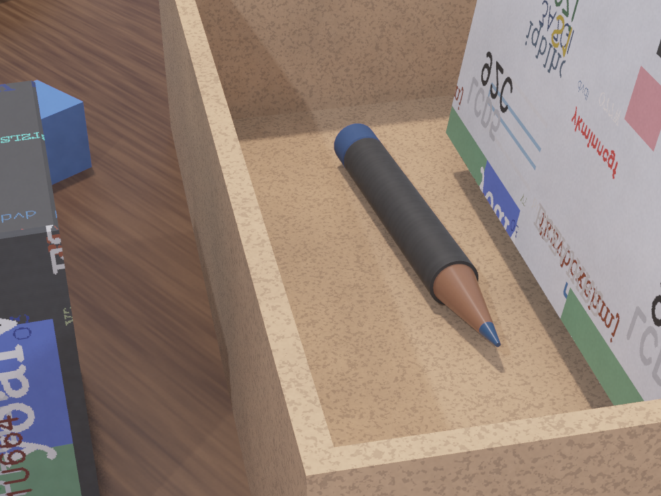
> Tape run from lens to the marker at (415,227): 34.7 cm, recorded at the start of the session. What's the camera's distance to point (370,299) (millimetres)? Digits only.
341
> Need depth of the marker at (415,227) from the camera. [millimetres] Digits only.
347
